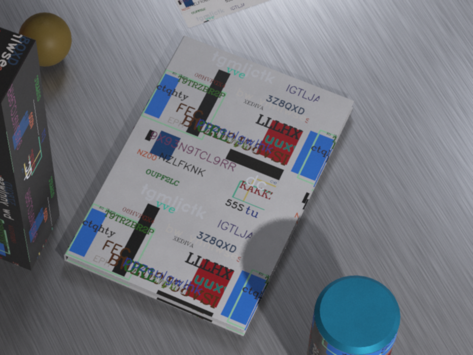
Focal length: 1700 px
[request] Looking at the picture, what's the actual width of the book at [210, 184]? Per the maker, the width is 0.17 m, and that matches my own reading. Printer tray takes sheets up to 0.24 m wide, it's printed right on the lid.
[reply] 0.17 m
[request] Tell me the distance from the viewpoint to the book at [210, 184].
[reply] 1.49 m
